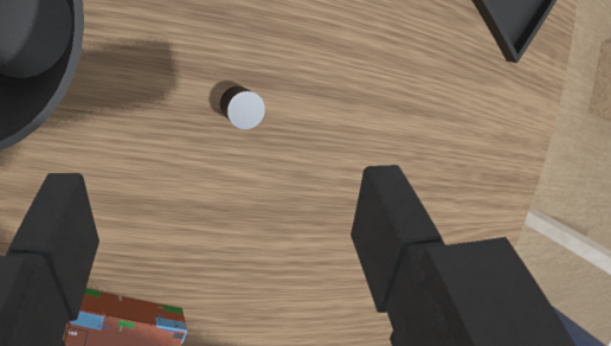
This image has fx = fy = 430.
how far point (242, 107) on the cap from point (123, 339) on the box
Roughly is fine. 16 cm
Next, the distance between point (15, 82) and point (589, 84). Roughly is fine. 232 cm
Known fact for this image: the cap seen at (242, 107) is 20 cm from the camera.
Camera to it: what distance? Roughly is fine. 20 cm
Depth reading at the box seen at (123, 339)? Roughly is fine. 21 cm
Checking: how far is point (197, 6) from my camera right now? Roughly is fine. 19 cm
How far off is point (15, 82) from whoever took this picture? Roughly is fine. 16 cm
